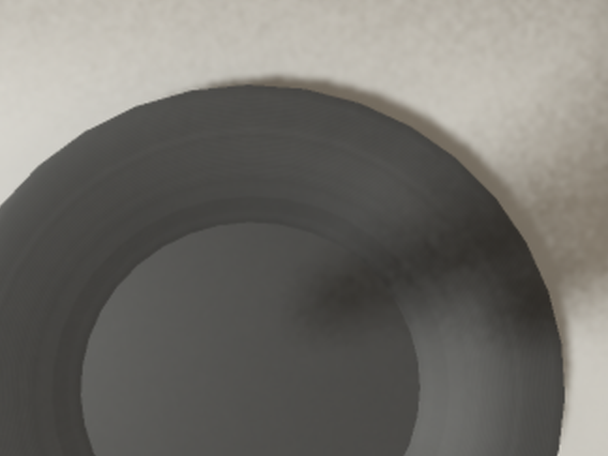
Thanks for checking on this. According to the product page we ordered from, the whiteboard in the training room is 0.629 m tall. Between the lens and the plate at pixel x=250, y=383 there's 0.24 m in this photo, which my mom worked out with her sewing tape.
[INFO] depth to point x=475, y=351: 0.24 m
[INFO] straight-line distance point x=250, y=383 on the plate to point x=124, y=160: 0.08 m
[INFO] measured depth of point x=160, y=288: 0.235 m
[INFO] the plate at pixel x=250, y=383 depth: 0.24 m
